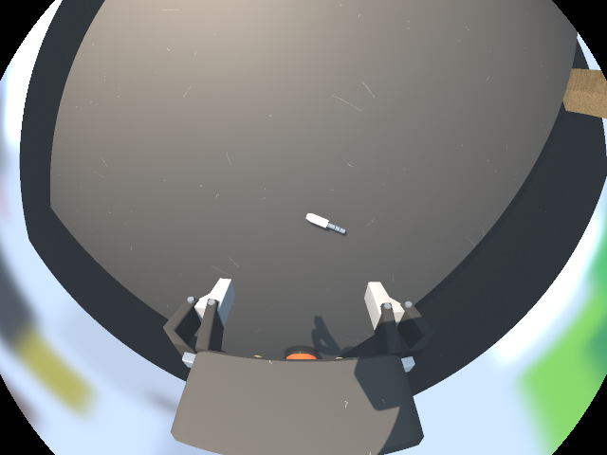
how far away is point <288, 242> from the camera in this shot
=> About 32.1 cm.
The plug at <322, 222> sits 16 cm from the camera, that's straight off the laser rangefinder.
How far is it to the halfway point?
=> That comes to 8 cm.
